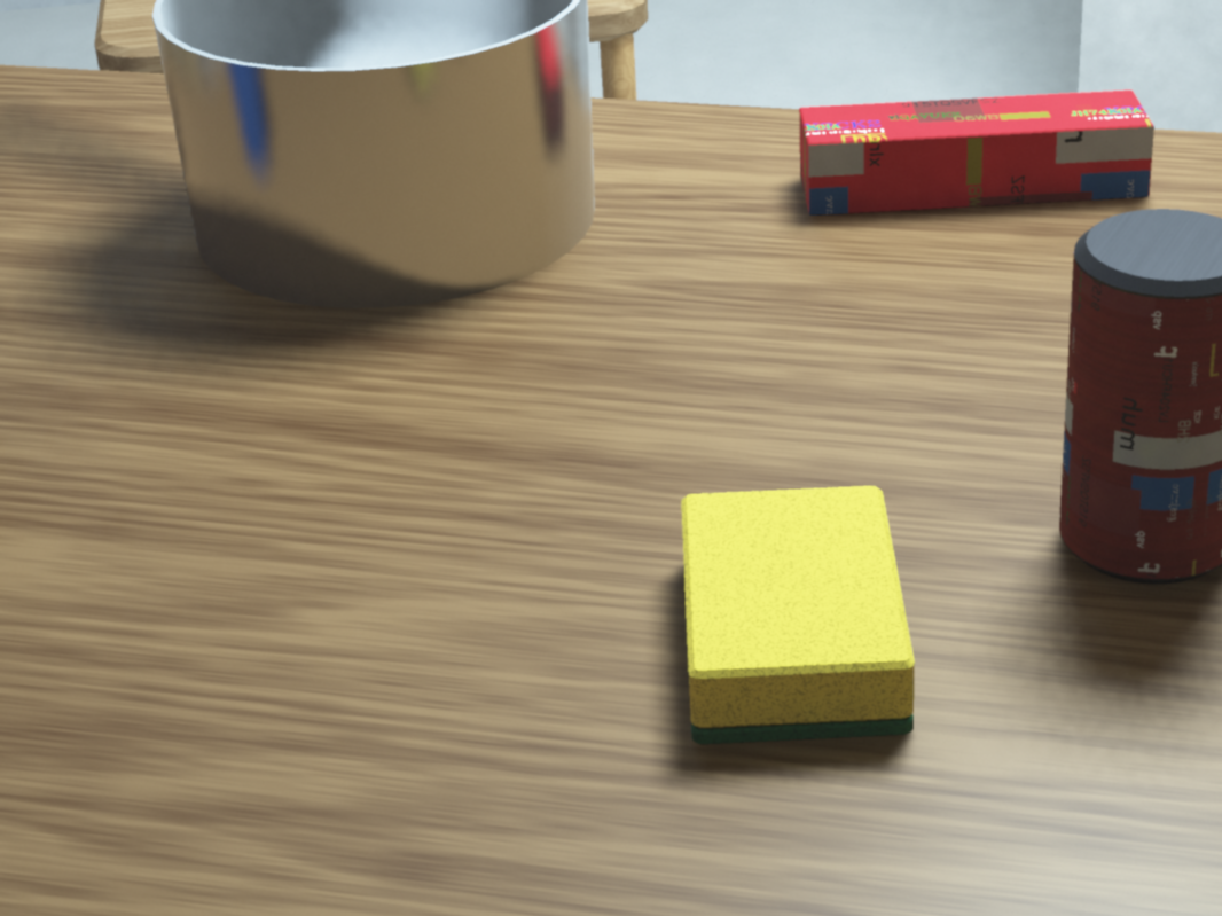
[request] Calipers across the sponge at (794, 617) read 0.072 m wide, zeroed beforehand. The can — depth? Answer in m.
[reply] 0.772
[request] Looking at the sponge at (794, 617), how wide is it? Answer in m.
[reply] 0.072
